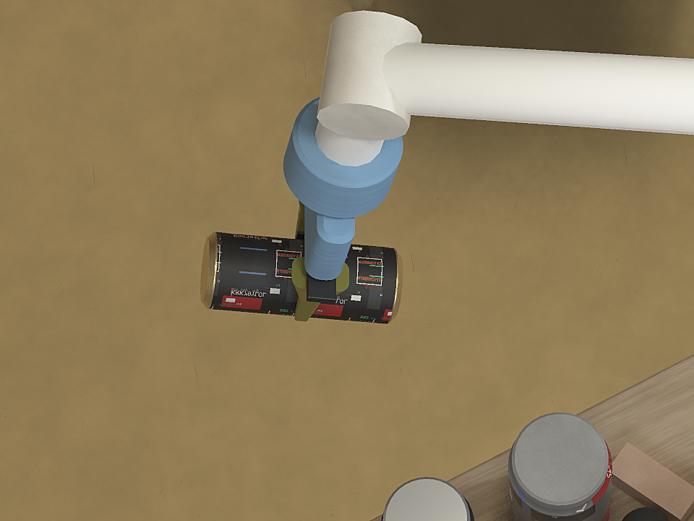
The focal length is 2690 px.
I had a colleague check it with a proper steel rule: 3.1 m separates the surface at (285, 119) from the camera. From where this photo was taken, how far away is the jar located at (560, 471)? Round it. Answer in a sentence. The depth is 1.8 m.
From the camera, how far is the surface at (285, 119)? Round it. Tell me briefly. Depth: 3.1 m.
